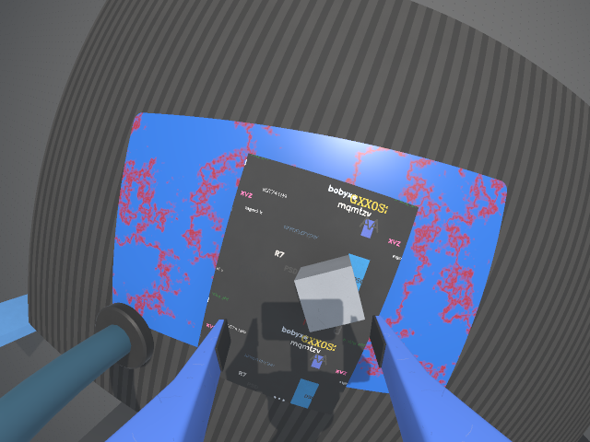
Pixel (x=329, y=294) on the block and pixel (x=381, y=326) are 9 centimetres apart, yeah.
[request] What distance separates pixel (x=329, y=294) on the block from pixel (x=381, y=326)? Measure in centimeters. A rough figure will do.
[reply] 9
